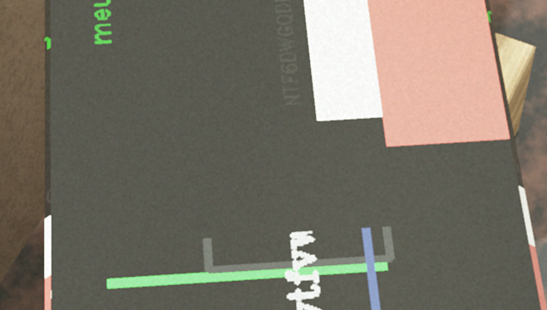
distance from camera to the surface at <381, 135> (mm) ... 211
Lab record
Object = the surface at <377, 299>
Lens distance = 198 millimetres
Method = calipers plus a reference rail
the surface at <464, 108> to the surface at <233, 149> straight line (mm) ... 30
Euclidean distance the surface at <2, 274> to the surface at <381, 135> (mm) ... 270
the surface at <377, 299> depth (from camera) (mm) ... 198
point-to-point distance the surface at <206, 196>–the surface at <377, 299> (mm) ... 25
